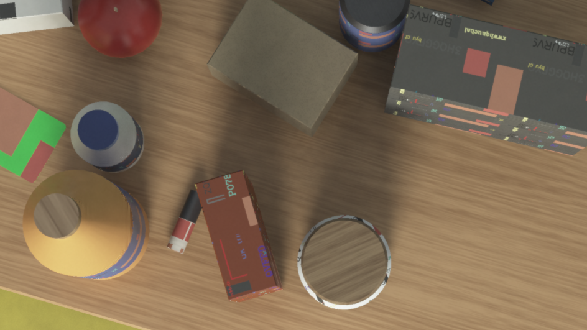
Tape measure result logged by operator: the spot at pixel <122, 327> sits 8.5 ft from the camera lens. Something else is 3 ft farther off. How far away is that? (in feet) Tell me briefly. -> That comes to 11.5 ft.
